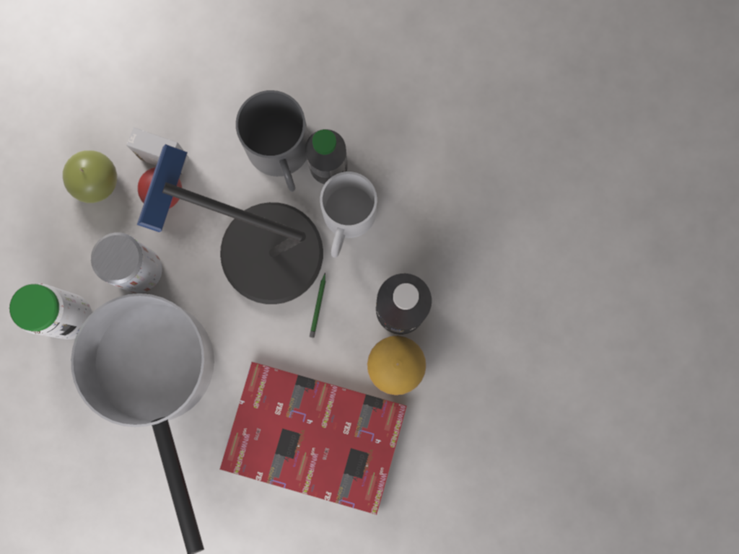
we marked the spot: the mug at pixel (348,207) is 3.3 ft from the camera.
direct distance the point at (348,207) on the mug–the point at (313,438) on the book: 0.8 ft
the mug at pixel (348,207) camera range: 3.3 ft
